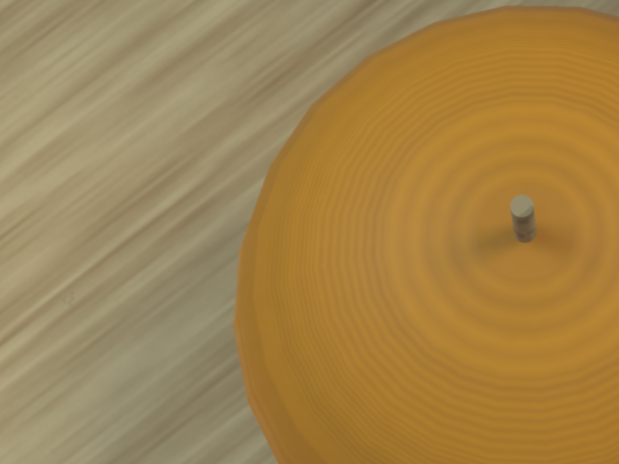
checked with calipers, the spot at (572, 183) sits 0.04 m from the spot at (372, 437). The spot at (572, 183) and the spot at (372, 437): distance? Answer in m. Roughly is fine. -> It's 0.04 m, as stated.
